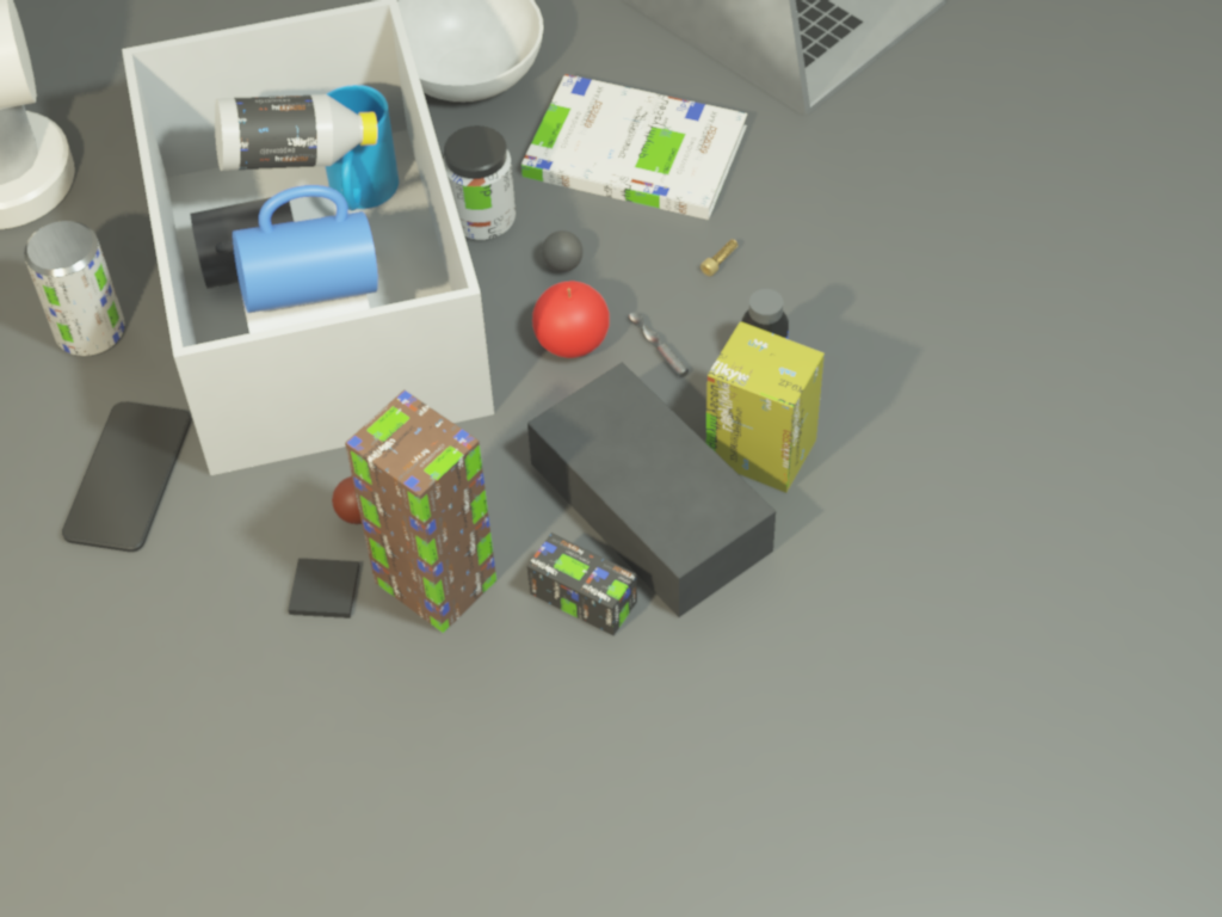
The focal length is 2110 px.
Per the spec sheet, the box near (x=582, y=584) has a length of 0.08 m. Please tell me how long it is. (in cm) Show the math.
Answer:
Physical size = 8.0 cm (your figure)
No estimate is needed, so the answer is 8.0 cm.
